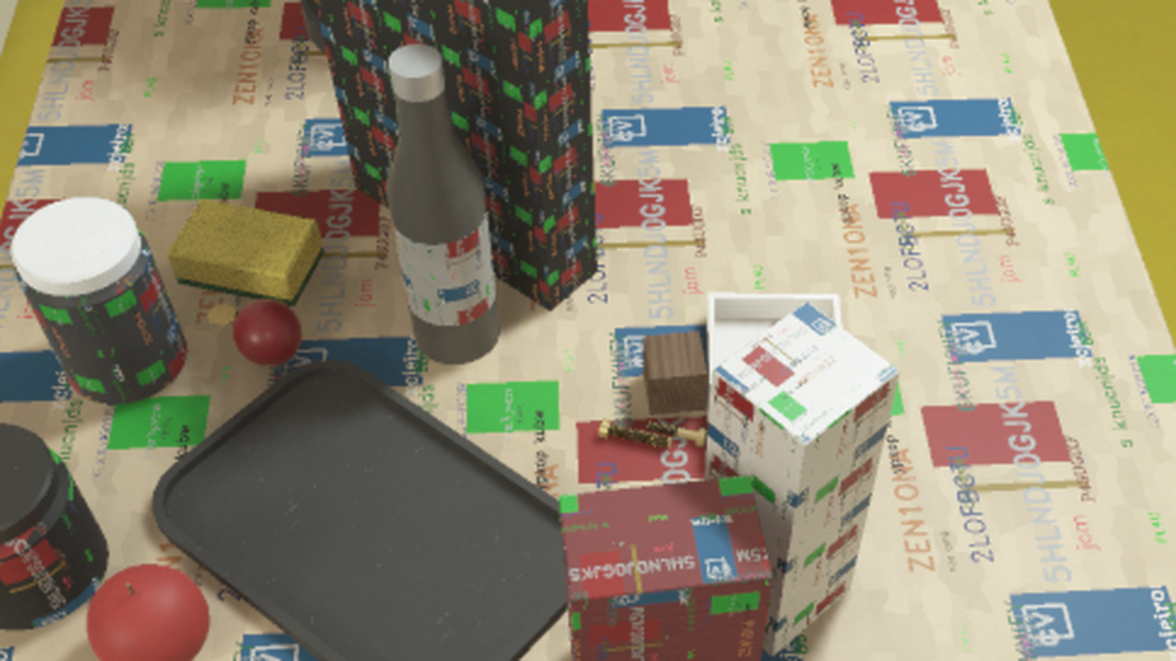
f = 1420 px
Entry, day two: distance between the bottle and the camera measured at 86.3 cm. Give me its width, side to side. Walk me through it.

Depth = 86.3 cm (given)
Endpoints: (389, 210), (485, 198)
Apparent size = √((485 - 389)² + (210 - 198)²) = 97 px
Real size = depth × apparent size / focal length = 86.3 × 97 / 1420 = 5.9 cm
